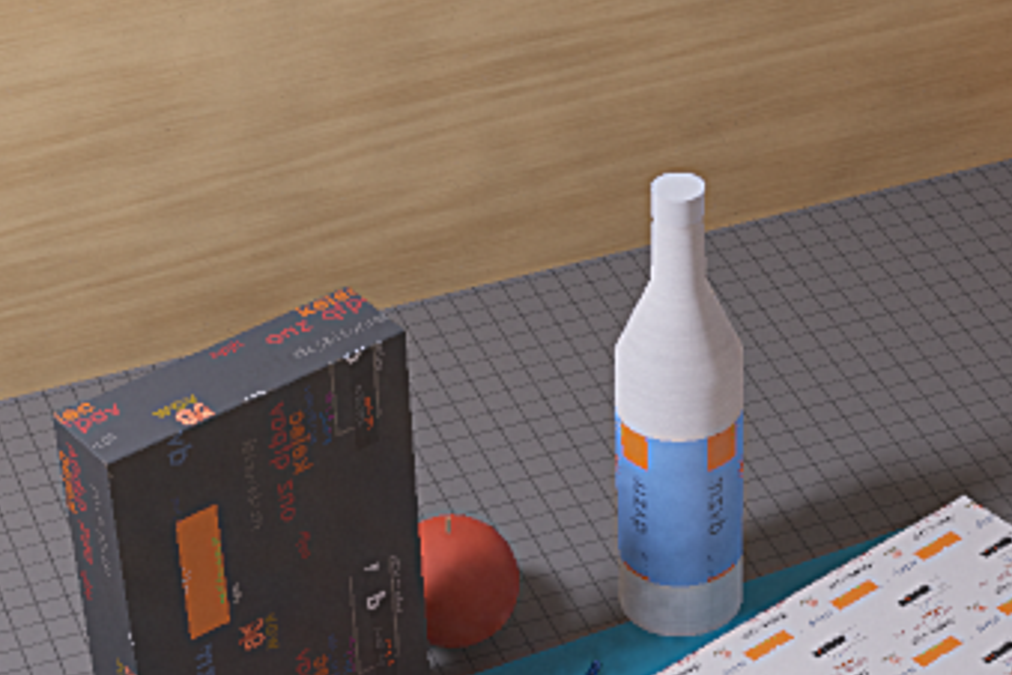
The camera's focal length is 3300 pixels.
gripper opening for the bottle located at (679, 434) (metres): 0.07
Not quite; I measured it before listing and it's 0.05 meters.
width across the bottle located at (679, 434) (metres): 0.05
